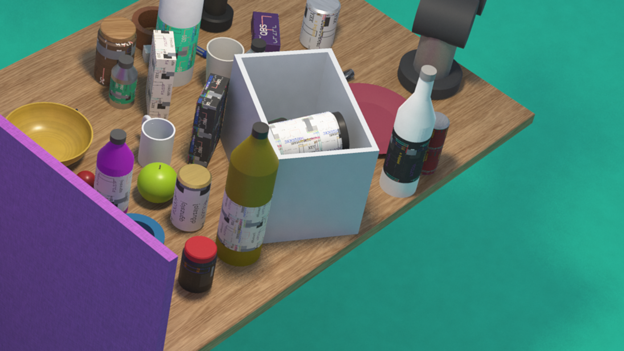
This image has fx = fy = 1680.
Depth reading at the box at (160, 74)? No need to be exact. Roughly 3.3 m.
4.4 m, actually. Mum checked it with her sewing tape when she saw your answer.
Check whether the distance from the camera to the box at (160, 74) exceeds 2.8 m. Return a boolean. True
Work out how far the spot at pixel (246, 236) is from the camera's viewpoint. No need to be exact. Roughly 4.1 m.
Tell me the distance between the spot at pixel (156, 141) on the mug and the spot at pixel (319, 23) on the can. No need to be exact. Roughly 0.7 m.
